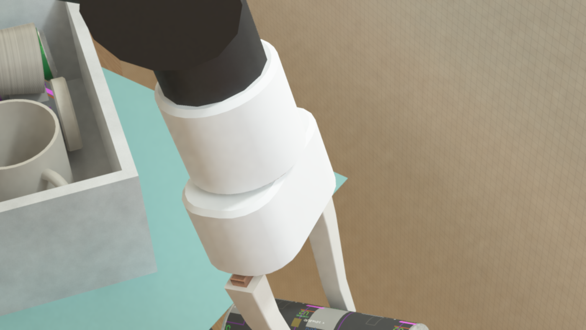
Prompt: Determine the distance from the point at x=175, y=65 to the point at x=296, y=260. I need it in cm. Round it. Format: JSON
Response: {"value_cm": 123}

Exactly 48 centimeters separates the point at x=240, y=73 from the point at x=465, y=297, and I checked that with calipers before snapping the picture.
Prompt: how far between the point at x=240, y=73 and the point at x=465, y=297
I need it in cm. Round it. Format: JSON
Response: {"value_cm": 48}

